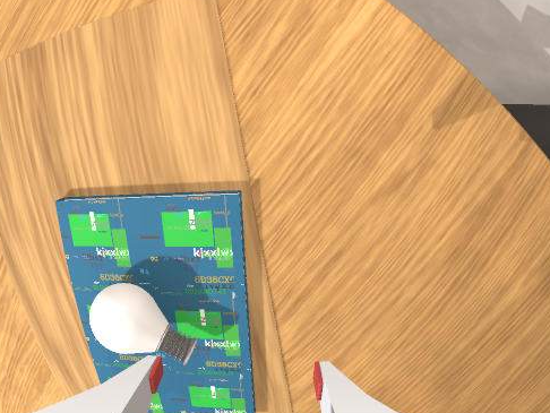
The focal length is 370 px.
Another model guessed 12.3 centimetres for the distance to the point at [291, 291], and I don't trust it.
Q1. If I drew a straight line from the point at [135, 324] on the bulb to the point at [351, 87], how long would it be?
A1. ~23.6 centimetres

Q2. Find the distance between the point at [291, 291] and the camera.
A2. ~30.5 centimetres

